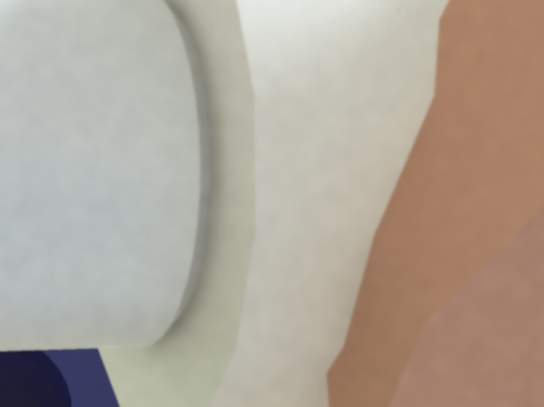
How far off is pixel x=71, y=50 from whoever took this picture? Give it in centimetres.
42 cm.
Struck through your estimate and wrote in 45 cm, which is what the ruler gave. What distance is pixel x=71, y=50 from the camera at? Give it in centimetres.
45 cm.
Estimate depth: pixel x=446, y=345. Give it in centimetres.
43.4 cm.
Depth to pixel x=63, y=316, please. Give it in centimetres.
45.6 cm.
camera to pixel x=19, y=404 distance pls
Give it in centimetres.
91.2 cm.
